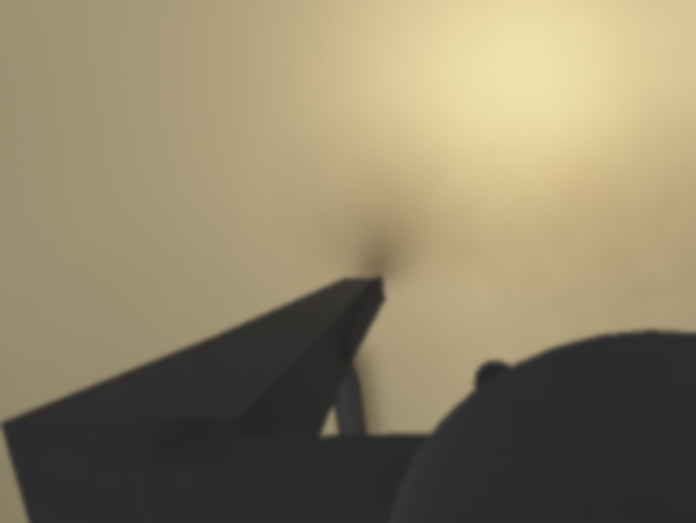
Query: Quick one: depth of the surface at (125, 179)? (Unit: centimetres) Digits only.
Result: 17
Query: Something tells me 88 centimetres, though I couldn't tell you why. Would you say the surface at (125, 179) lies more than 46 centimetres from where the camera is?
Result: No.
